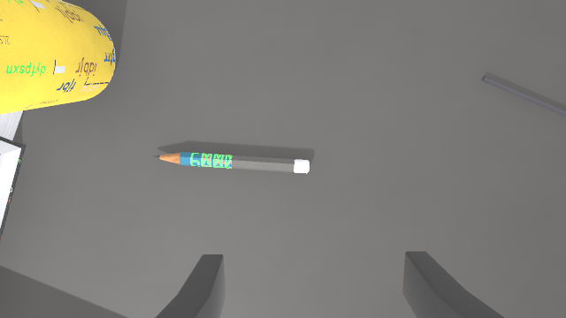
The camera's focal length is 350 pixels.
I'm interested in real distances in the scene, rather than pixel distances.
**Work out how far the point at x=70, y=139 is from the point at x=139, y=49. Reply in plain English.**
Taking depth into account, the point at x=70, y=139 and the point at x=139, y=49 are 7 cm apart.

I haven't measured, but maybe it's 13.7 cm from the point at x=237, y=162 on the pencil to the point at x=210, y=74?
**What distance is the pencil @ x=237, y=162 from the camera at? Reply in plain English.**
Seen from the camera, the pencil @ x=237, y=162 lies at a depth of 21 cm.

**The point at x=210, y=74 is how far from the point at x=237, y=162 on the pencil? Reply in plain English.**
The Euclidean distance from the point at x=237, y=162 on the pencil to the point at x=210, y=74 measures 5.4 cm.

